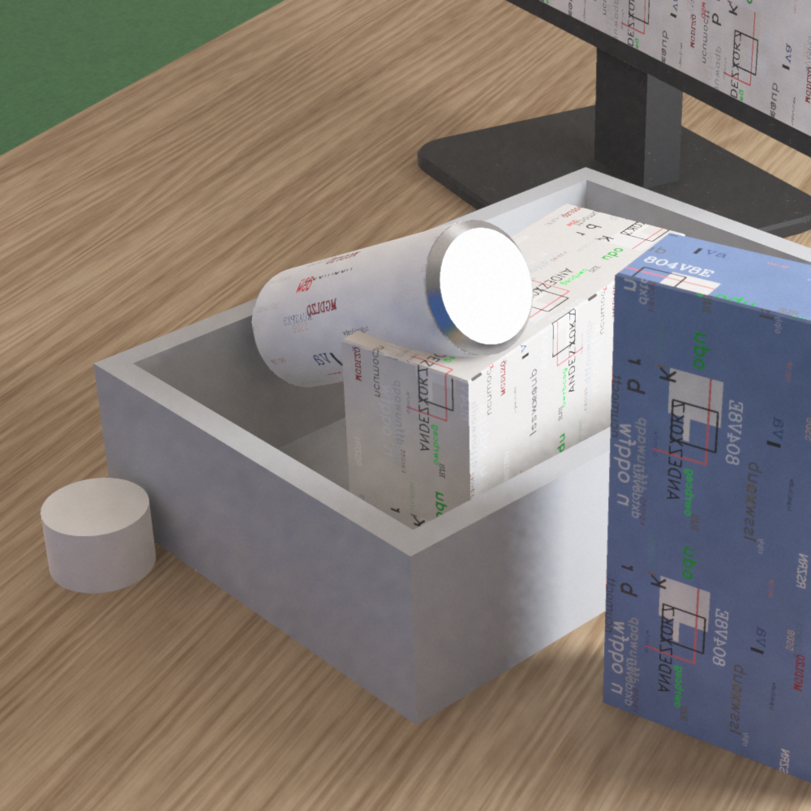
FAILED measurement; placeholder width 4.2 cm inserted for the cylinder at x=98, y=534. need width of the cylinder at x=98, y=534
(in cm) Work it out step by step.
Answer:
Distance from the camera ≈ 74.2 cm
Endpoints: (45, 542), (152, 528)
Span in the image = √((152 - 45)² + (542 - 528)²) = 108 px
Focal length ≈ 1800 px
Actual span = distance from the camera × span in the image / focal length = 74.2 × 108 / 1800 = 4.5 cm
